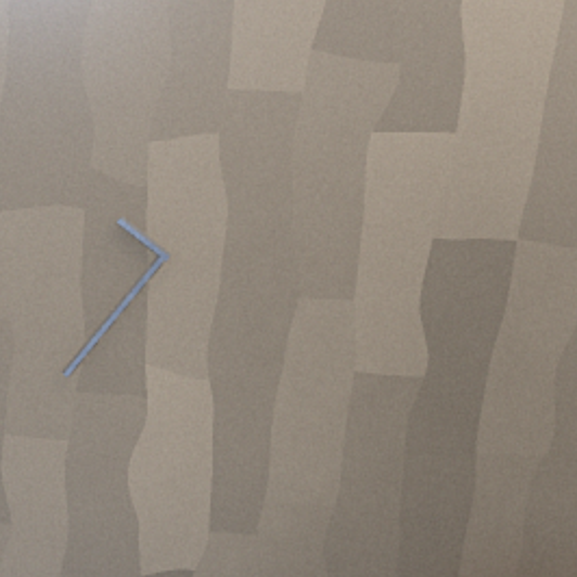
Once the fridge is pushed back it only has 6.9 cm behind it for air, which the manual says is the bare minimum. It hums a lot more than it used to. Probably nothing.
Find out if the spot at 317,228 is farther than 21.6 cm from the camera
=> yes
